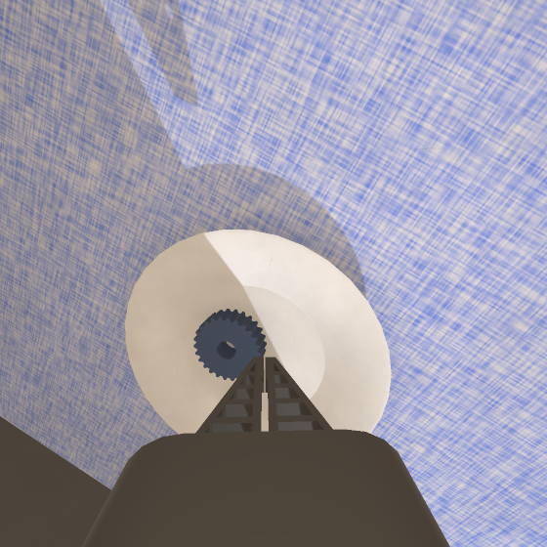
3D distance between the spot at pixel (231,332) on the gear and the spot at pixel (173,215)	9.8 cm
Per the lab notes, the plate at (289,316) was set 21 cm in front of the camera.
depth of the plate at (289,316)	21 cm
